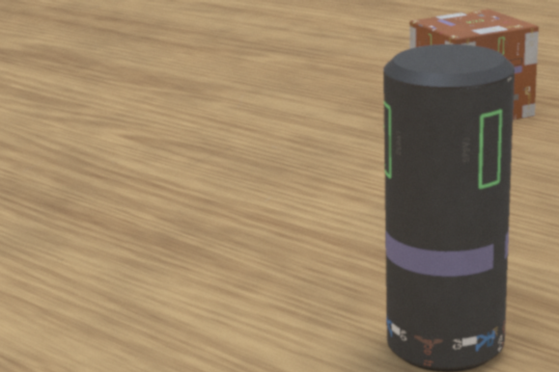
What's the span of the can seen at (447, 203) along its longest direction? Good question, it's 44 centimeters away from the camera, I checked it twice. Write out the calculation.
Distance from the camera = 44.0 cm (given)
Endpoints: (448, 44), (448, 371)
Span in pixels = 371 - 44 = 327 px
Focal length ≈ 1130 px
Physical span = distance from the camera * span in pixels / focal length = 44.0 * 327 / 1130 = 12.7 cm
